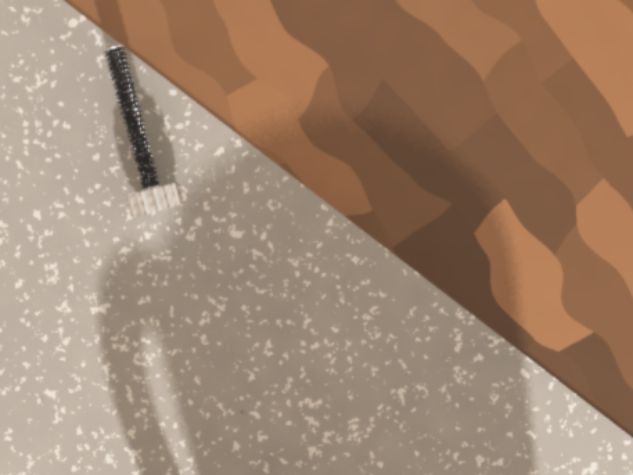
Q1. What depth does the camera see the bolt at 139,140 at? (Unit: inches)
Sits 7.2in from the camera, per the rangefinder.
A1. 7.2in

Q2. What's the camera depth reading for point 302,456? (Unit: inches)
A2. Approximately 8.2in

